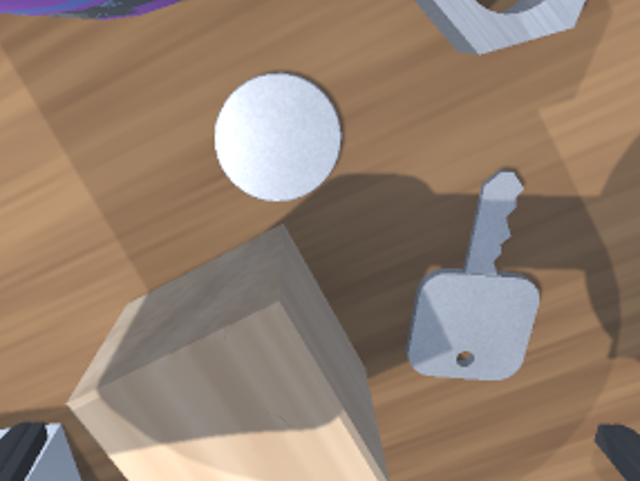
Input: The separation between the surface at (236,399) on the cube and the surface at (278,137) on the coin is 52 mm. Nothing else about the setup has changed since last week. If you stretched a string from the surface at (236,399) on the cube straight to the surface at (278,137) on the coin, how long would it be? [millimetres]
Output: 52 mm.
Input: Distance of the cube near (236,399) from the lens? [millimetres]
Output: Roughly 89 mm.
